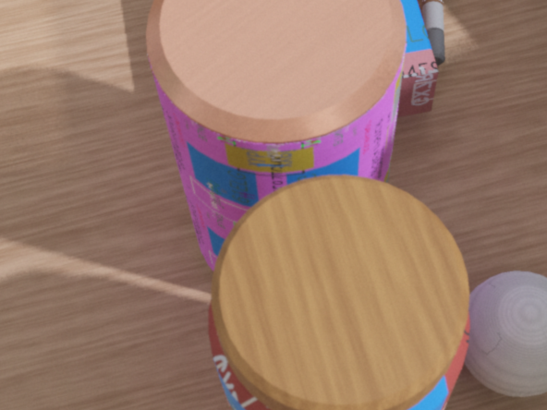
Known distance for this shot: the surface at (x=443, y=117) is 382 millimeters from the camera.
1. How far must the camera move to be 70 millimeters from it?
That comes to 312 millimeters.
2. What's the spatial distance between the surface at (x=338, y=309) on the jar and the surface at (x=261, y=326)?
It comes to 17 millimeters.
